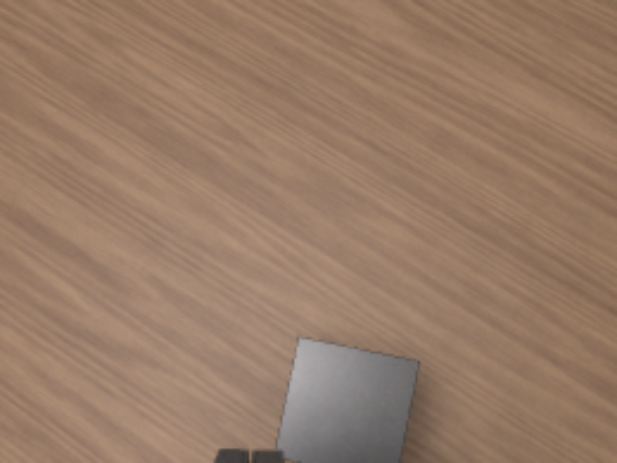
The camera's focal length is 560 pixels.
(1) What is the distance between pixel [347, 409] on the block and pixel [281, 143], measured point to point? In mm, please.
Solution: About 136 mm.
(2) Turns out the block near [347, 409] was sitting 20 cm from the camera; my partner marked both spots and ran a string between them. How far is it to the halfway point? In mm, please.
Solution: 100 mm.
